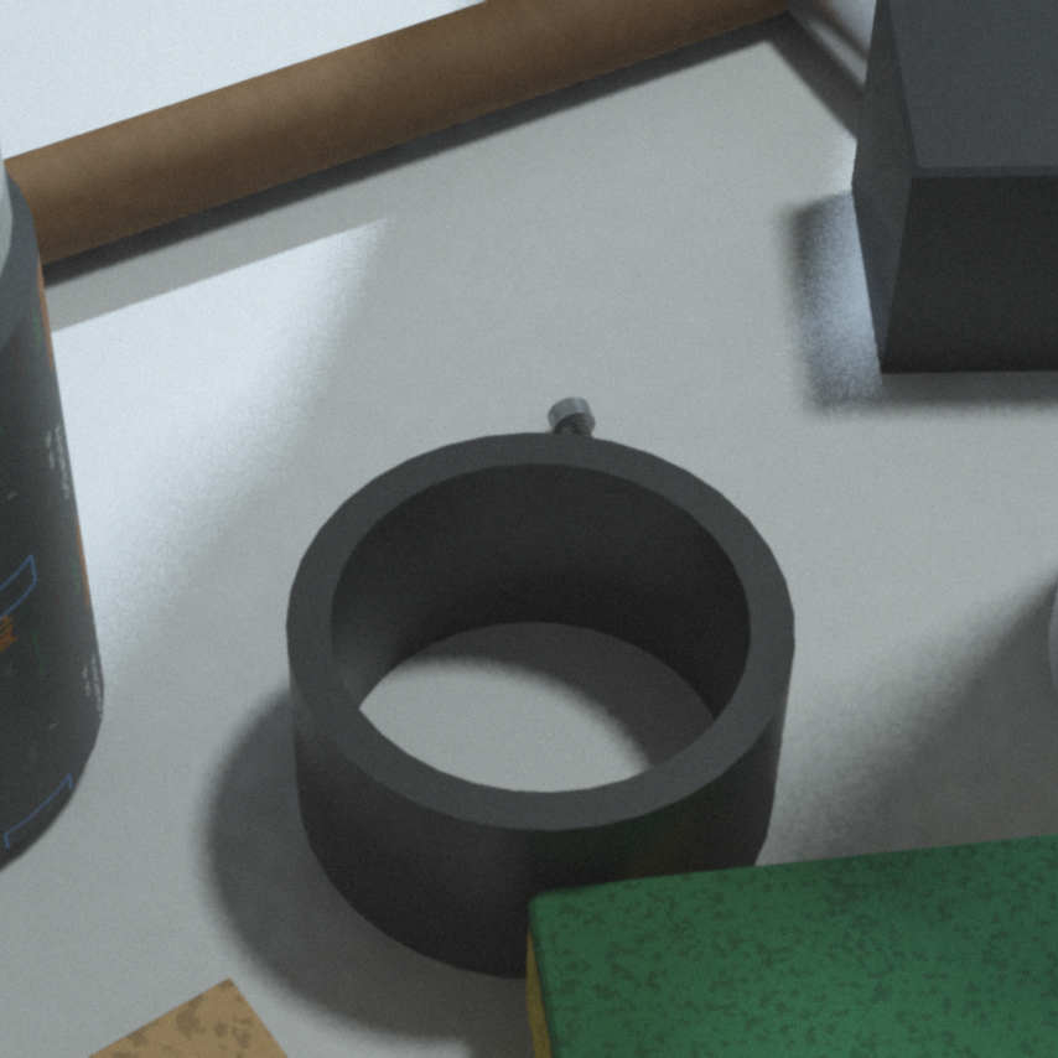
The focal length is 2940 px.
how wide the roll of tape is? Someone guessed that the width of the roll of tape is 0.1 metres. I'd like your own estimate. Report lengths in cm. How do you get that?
Distance ~ 52.3 cm
Endpoints: (292, 722), (789, 686)
Size in the image = sqrt((789 - 292)**2 + (722 - 686)**2) = 498 px
True size = distance * size in the image / focal length = 52.3 * 498 / 2940 = 8.9 cm
